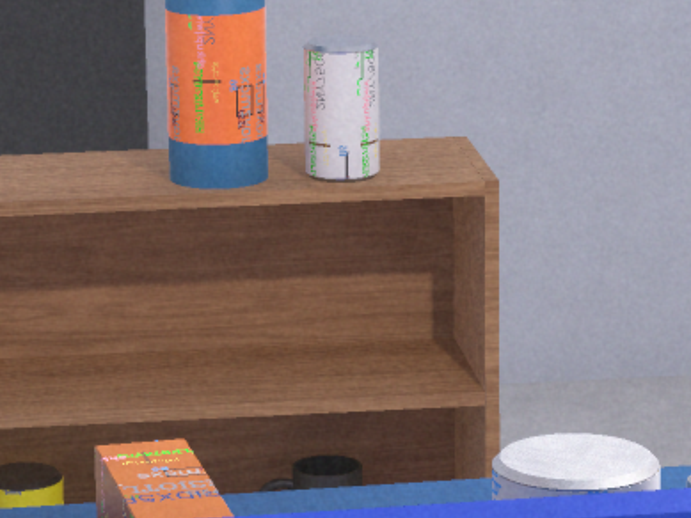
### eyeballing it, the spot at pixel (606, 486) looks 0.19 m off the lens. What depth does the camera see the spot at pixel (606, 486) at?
1.73 m

